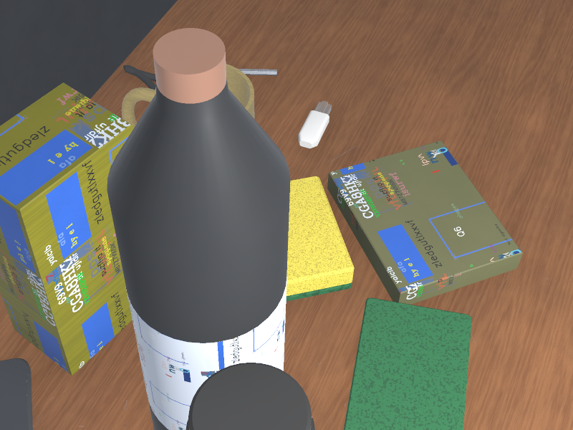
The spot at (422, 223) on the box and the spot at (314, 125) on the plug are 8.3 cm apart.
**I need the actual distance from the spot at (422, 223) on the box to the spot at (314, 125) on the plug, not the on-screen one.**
8.3 cm

